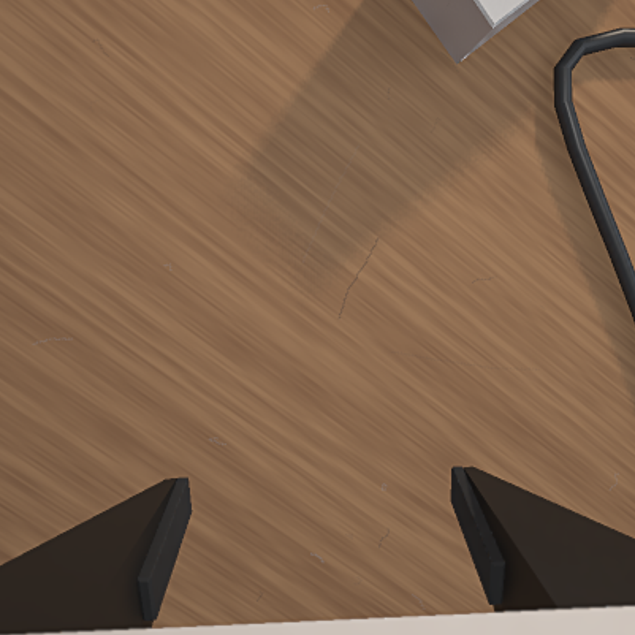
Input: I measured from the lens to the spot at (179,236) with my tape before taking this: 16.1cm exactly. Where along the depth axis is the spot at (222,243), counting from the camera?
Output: roughly 16.2cm
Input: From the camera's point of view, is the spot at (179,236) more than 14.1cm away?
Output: yep
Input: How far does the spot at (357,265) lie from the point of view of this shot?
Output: roughly 16.7cm
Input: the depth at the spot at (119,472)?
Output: roughly 16.5cm
